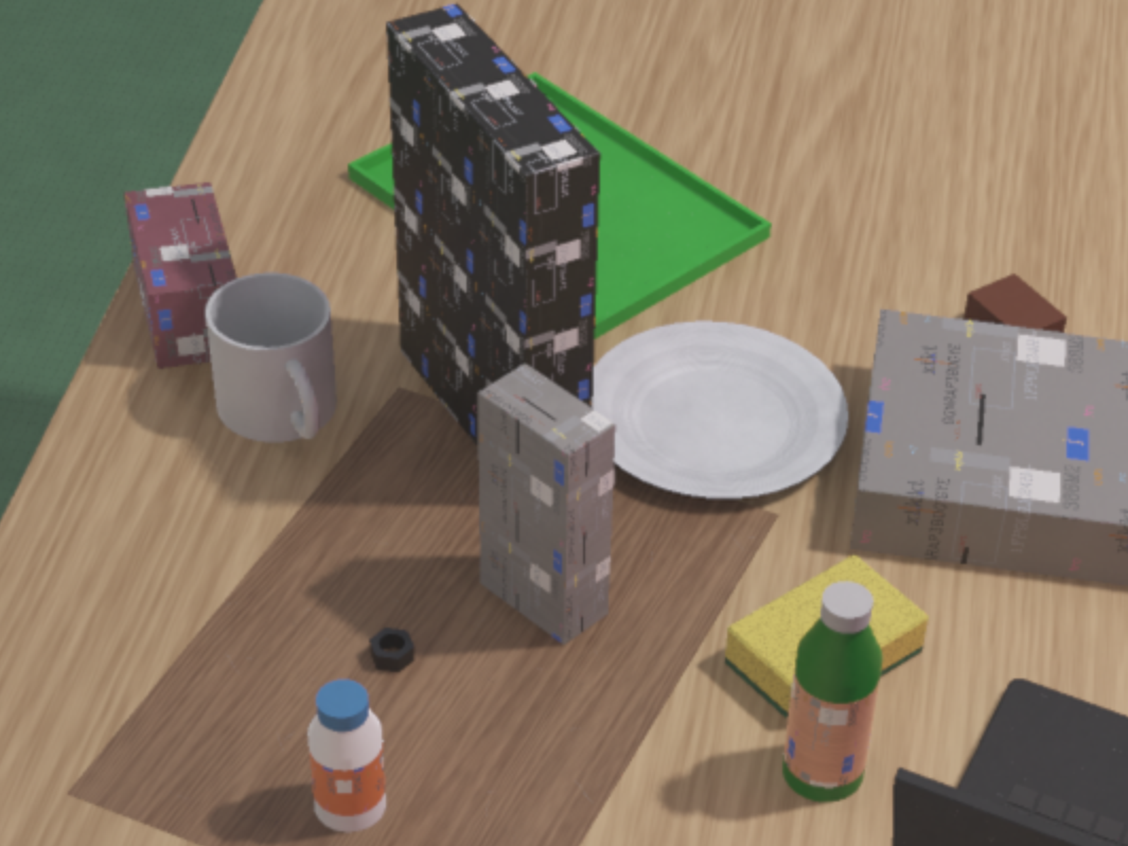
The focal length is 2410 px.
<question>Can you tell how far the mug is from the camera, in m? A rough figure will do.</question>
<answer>Approximately 1.7 metres.</answer>
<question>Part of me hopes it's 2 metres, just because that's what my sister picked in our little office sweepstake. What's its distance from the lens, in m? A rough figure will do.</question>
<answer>Approximately 1.7 metres.</answer>
